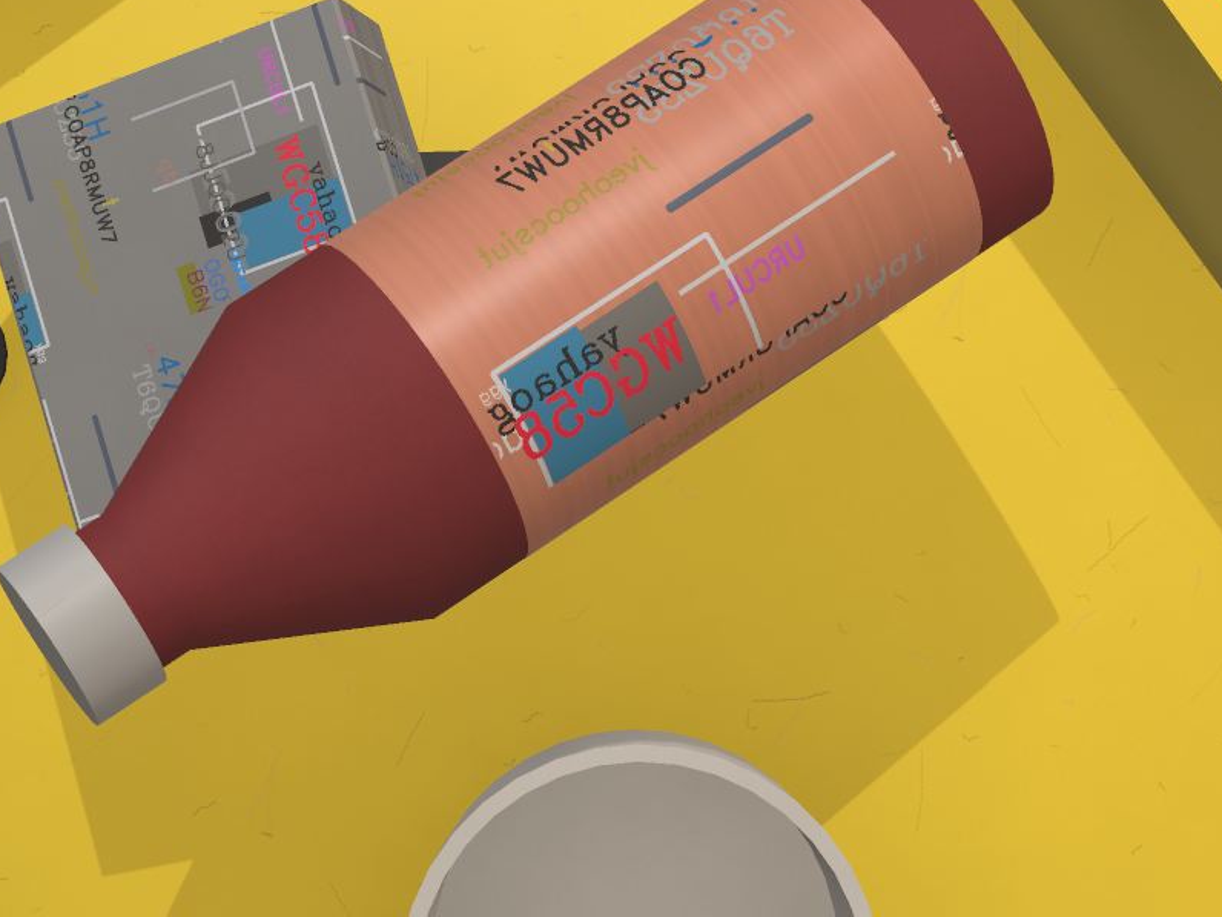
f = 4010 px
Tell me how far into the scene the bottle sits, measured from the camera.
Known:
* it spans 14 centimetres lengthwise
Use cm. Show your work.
Physical size ≈ 14.0 cm (your figure)
Opposite edges: (42, 651), (992, 28)
Apparent size = √((992 - 42)² + (651 - 28)²) = 1136 px
Depth = focal length × physical size / apparent size = 4010 × 14.0 / 1136 = 49.4 cm
